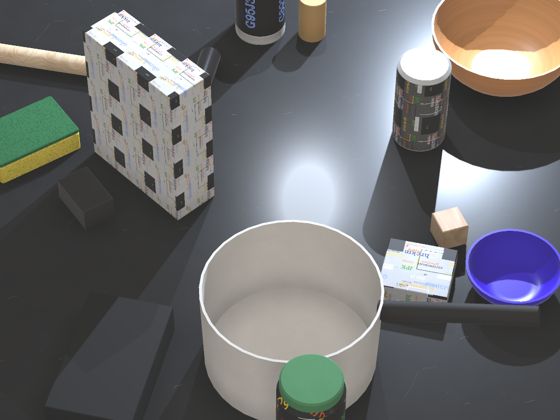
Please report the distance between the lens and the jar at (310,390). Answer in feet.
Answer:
Somewhere near 6 ft.
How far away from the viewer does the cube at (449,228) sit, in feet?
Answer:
Around 6.9 ft.
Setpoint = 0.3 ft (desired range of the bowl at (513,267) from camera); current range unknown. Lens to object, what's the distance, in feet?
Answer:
Approximately 6.9 ft.
